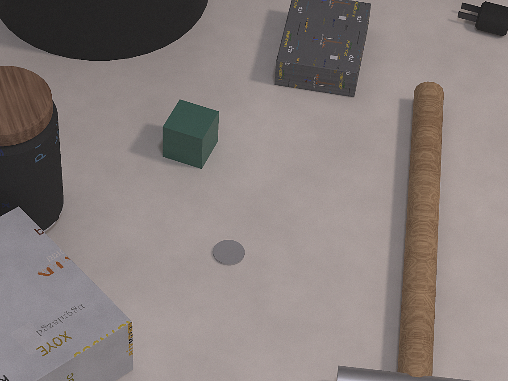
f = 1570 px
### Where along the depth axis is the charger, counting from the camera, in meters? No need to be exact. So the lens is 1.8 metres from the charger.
1.8

